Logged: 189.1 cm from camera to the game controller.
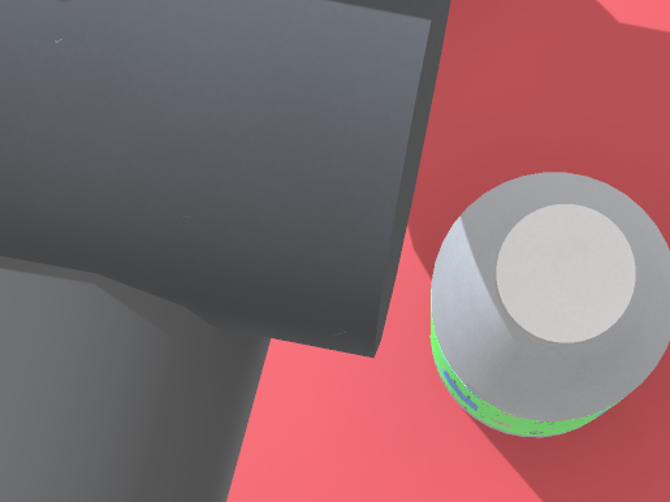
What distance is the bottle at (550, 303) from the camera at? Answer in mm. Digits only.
617
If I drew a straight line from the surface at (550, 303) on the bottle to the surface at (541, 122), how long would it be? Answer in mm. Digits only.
193
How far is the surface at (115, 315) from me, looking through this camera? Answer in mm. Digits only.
376
